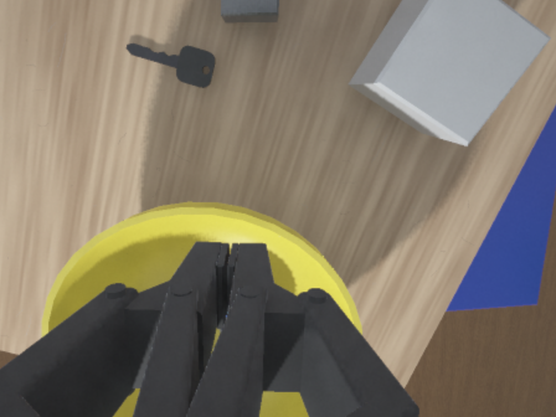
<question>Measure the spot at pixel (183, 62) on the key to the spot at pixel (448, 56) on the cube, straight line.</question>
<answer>121 millimetres.</answer>
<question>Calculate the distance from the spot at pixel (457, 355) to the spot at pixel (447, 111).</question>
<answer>1365 millimetres.</answer>
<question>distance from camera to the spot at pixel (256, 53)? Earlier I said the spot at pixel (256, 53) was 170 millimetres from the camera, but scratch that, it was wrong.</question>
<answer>184 millimetres.</answer>
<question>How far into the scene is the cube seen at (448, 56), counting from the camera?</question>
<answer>143 millimetres.</answer>
